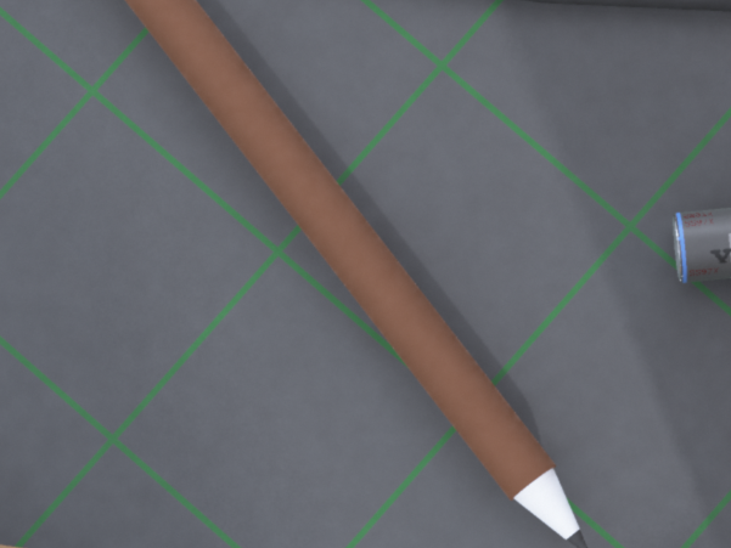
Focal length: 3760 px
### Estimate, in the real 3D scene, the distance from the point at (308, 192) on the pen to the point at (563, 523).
approx. 6.2 cm

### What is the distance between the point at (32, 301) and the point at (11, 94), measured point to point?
approx. 3.2 cm

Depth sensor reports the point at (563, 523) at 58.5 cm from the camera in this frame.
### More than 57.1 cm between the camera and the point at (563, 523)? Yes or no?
yes

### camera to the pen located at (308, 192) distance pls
approx. 59 cm

